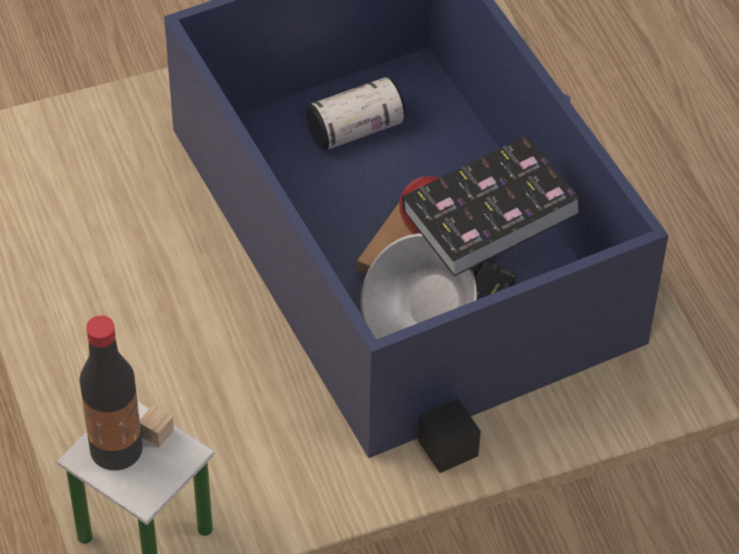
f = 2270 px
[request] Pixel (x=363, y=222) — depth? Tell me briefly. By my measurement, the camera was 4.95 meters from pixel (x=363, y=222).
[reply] 4.95 meters, as you mentioned.
